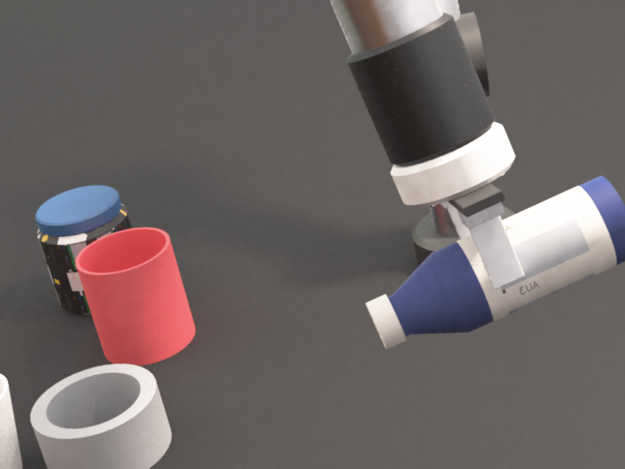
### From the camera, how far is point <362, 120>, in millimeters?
1589

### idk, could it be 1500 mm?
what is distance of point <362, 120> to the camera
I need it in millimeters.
1589

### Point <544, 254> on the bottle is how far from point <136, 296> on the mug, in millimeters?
474

